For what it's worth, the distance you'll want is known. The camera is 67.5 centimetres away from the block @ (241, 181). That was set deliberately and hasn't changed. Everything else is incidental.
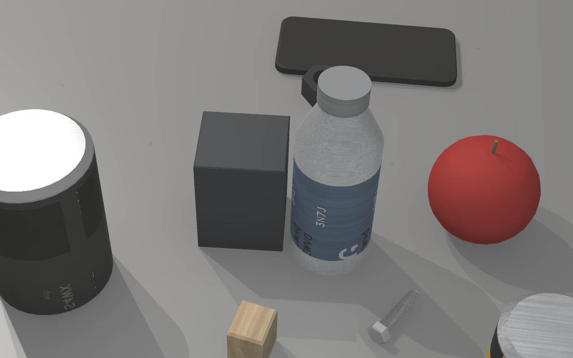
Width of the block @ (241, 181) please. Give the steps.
Distance = 67.5 cm (as stated)
Endpoints: (194, 178), (287, 183)
Size in the image = sqrt((287 - 194)^2 + (183 - 178)^2) = 93 px
Focal length ≈ 920 px
True size = distance * size in the image / focal length = 67.5 * 93 / 920 = 6.8 cm
